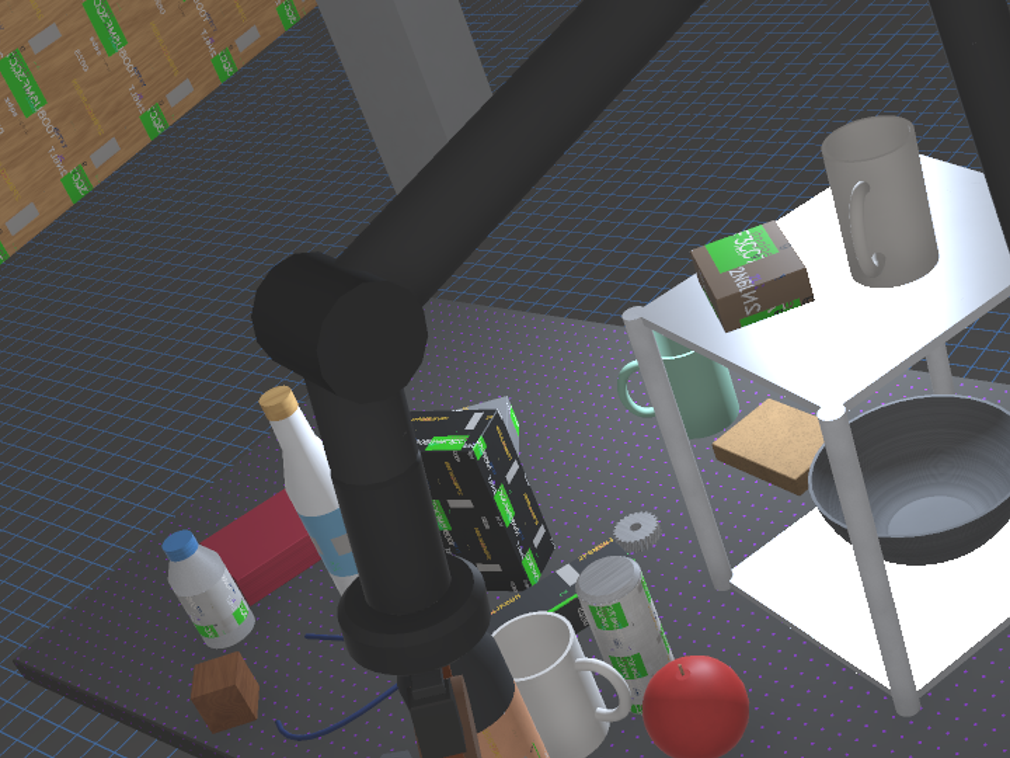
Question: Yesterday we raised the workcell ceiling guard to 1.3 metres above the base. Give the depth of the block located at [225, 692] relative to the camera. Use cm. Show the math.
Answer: Real size ≈ 5.9 cm
Endpoints: (194, 703), (256, 682)
Size in the image = √((256 − 194)² + (703 − 682)²) = 65 px
Focal length ≈ 1590 px
Depth = focal length × real size / size in the image = 1590 × 5.9 / 65 = 144.3 cm
